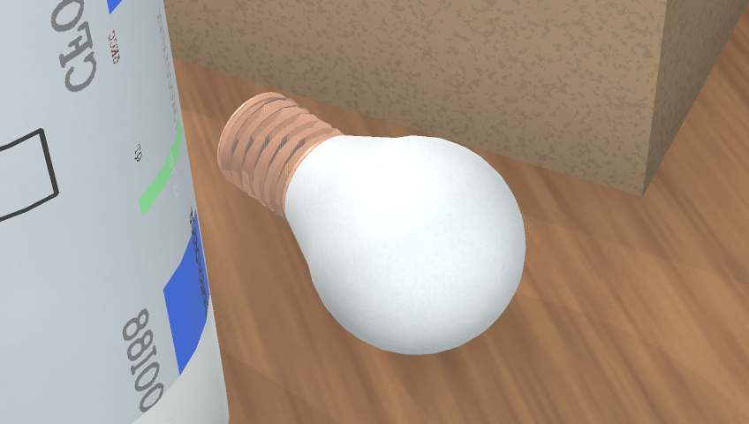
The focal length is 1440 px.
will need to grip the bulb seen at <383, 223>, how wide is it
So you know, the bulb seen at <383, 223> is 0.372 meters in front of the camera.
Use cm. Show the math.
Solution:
Distance from the camera = 37.2 cm, as given
Edges: (338, 321), (389, 138)
Apparent size = sqrt((389 - 338)**2 + (321 - 138)**2) = 190 px
Physical size = distance from the camera * apparent size / focal length = 37.2 * 190 / 1440 = 4.9 cm
